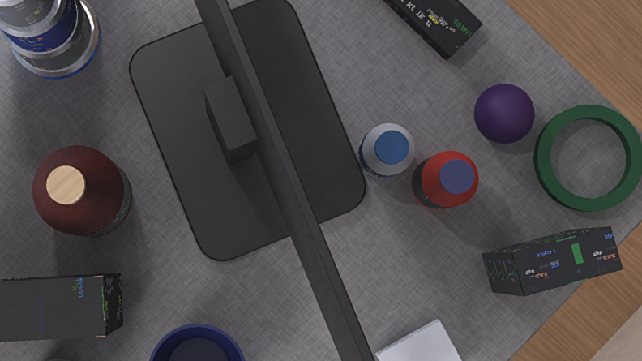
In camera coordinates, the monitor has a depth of 151 cm.
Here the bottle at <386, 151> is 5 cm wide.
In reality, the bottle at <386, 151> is 5 cm wide.
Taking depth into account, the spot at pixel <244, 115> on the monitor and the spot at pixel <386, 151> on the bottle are 23 cm apart.
